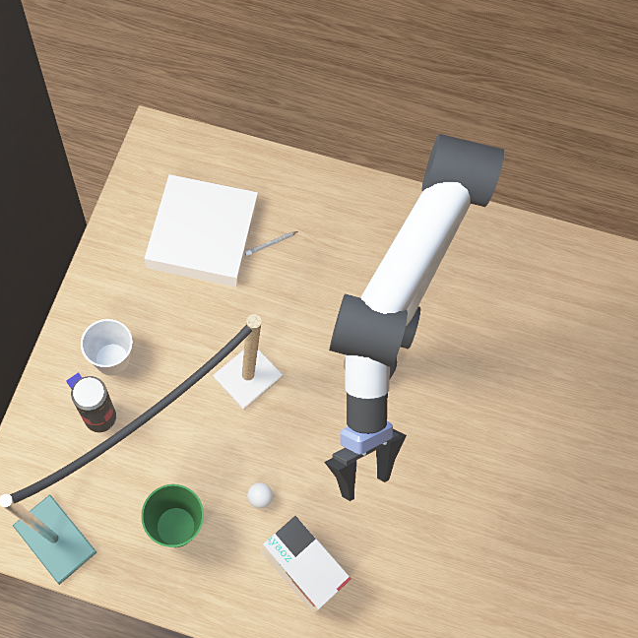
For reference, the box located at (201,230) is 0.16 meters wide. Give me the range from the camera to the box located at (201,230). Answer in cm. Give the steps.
Real size ≈ 16.0 cm (from the question)
Opposite edges: (155, 220), (248, 240)
Apparent size = √((248 - 155)² + (240 - 220)²) = 95 px
Focal length ≈ 820 px
Distance = focal length · real size / apparent size = 820 · 16.0 / 95 = 138.1 cm
